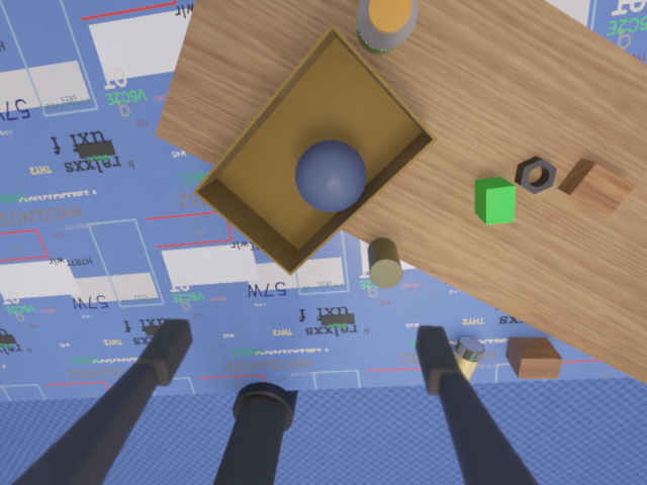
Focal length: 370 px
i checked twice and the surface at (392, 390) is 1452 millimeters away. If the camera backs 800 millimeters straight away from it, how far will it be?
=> 2252 millimeters
